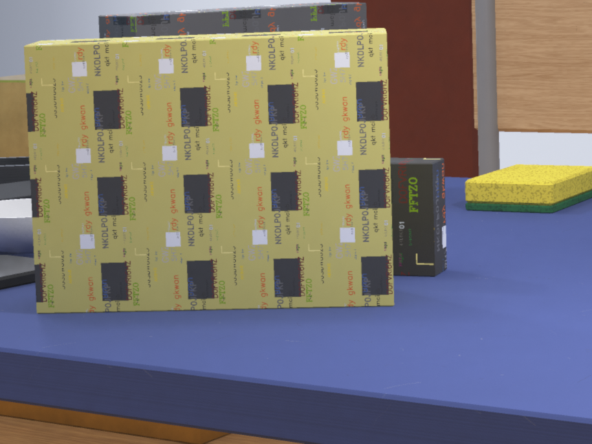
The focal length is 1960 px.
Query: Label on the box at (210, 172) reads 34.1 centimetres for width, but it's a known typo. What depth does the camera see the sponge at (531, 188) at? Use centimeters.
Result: ~150.1 centimetres
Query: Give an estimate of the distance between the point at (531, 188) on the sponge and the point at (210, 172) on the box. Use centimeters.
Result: ~43.9 centimetres
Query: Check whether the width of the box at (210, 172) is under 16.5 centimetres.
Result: No
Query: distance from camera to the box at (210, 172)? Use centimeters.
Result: ~114.5 centimetres
